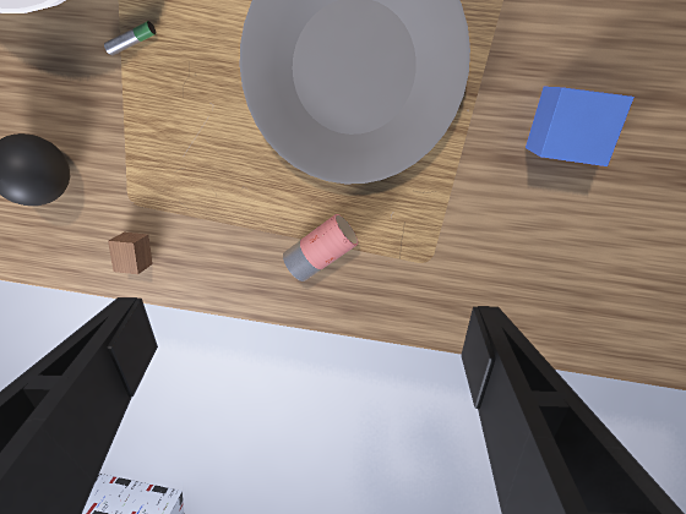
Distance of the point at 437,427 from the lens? around 1.386 m
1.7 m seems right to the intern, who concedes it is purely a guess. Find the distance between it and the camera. around 1.386 m
